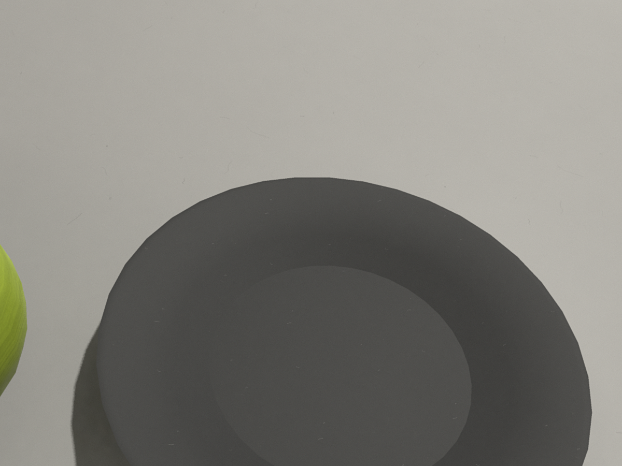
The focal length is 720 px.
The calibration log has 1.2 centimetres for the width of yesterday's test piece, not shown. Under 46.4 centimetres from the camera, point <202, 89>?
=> yes
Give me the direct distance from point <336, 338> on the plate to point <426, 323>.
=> 3.9 centimetres
